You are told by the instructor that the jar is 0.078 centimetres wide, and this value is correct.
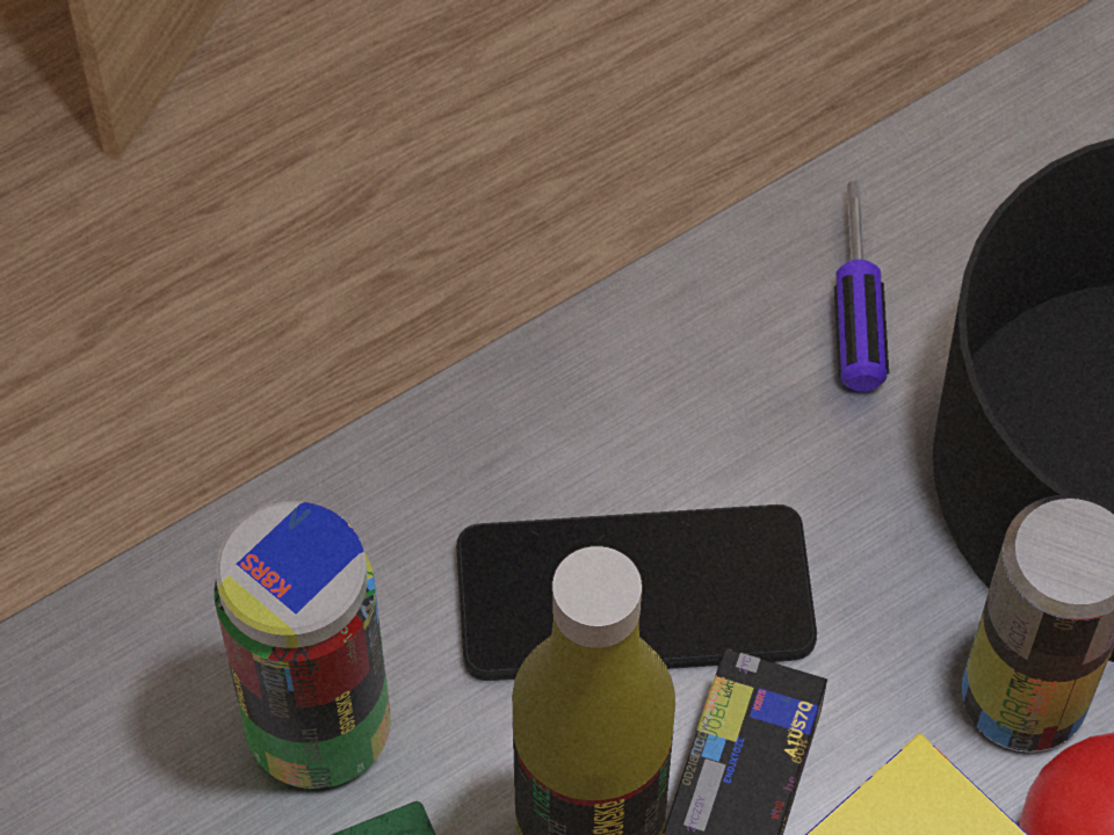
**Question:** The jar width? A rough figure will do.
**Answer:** I think there's been a mix-up: it looks like 6 centimetres, not 0.078 centimetres.

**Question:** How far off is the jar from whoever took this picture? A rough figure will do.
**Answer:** About 105 centimetres.

